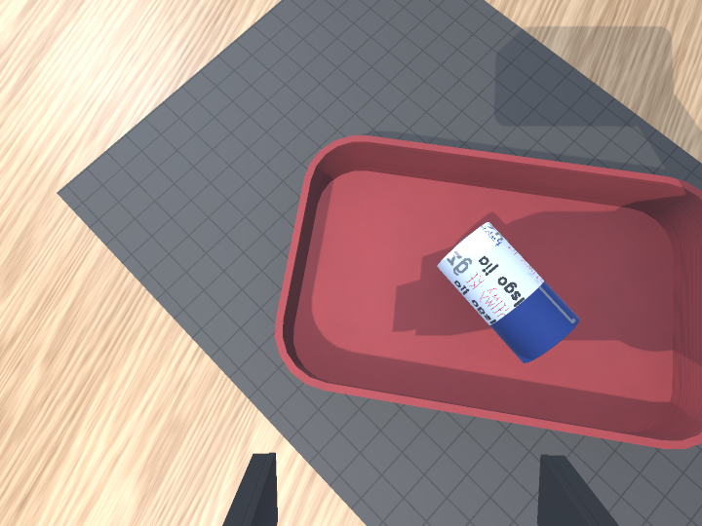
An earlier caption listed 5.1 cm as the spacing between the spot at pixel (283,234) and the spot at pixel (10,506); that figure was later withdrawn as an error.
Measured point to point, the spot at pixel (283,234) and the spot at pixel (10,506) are 18.8 cm apart.
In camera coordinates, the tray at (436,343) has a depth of 24.2 cm.
